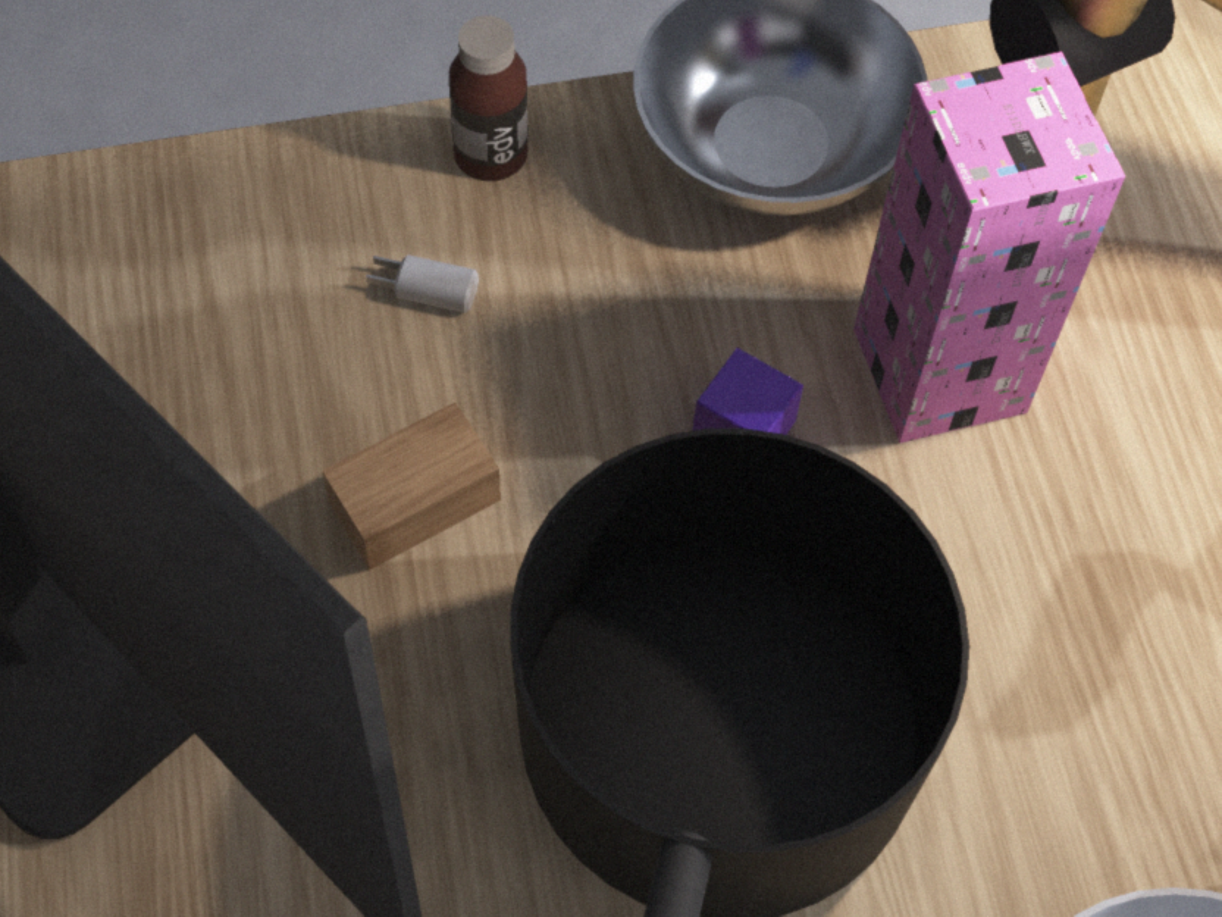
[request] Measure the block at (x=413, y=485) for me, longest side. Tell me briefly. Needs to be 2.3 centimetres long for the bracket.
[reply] Along its longest axis, the block at (x=413, y=485) measures 8.2 centimetres.
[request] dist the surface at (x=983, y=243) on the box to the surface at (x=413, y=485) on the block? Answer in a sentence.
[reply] The direct distance between the surface at (x=983, y=243) on the box and the surface at (x=413, y=485) on the block works out to 30.4 centimetres.
